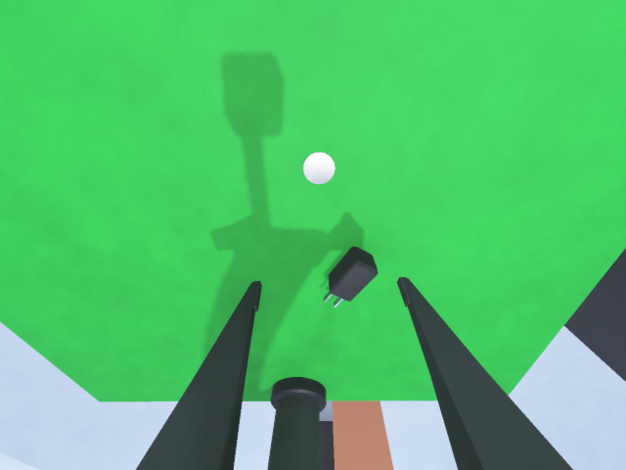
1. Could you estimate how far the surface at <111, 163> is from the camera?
17.8 cm
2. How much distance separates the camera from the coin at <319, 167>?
17.3 cm
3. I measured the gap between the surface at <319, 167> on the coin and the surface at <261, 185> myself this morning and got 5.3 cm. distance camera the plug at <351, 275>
20.3 cm
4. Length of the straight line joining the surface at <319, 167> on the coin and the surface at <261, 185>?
5.3 cm
